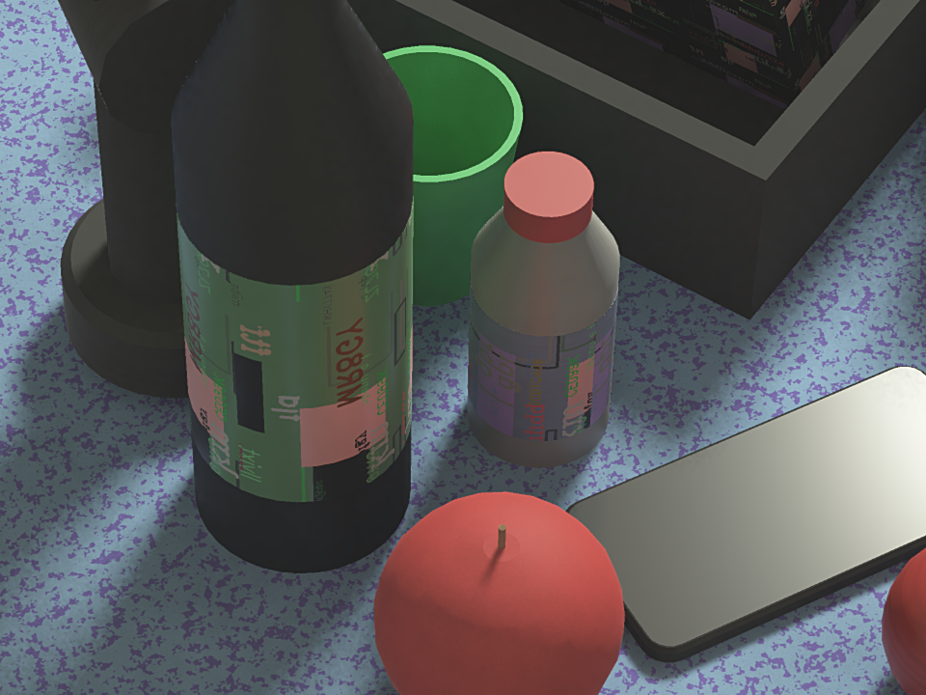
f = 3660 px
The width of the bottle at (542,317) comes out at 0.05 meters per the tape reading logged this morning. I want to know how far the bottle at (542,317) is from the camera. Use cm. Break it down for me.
Real size ≈ 5.0 cm (given)
Edges: (470, 307), (615, 312)
Size in the image = √((615 - 470)² + (312 - 307)²) = 145 px
Distance from the camera = focal length · real size / size in the image = 3660 · 5.0 / 145 = 126.2 cm
